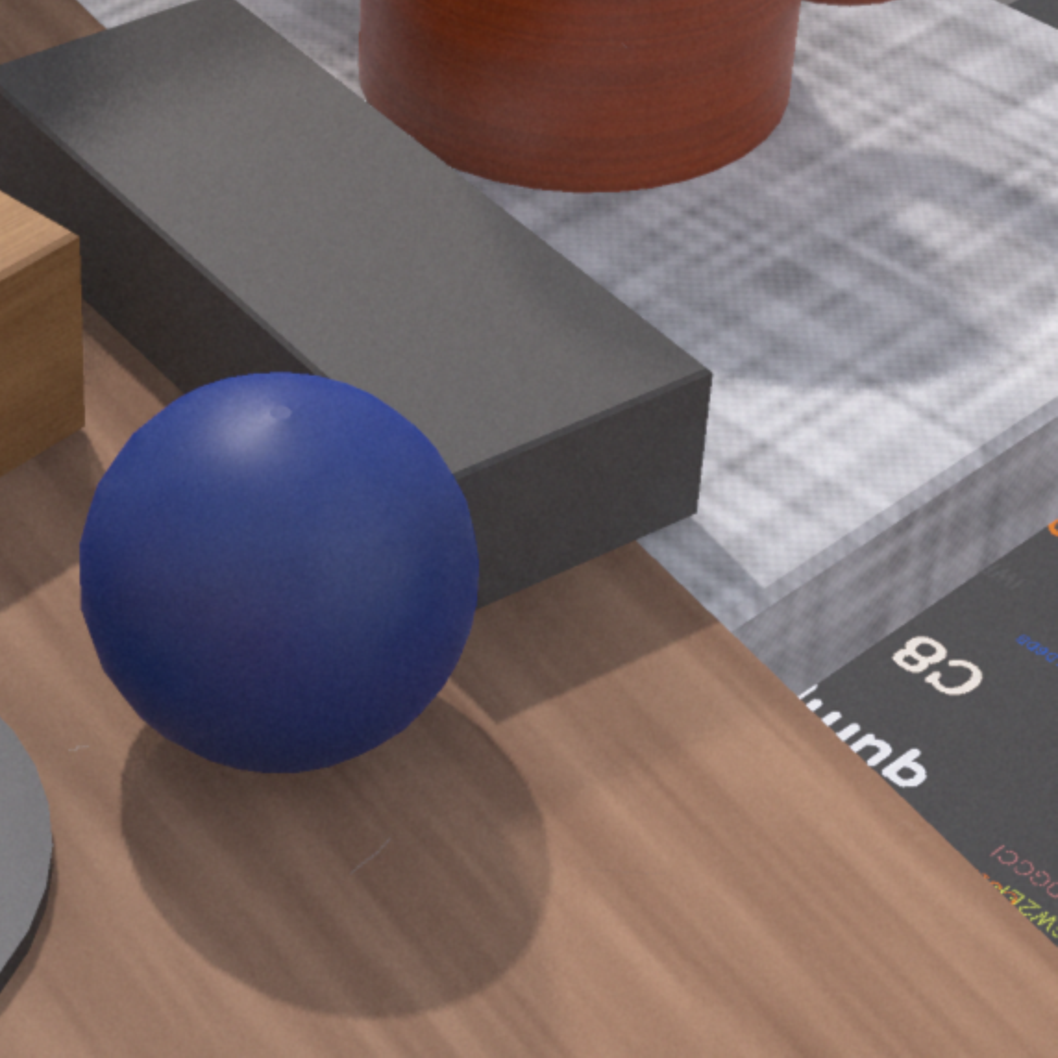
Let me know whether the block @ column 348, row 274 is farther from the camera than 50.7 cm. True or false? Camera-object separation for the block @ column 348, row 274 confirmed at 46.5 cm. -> False.
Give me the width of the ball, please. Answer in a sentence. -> Width-wise, the ball comes in at 4.8 cm.
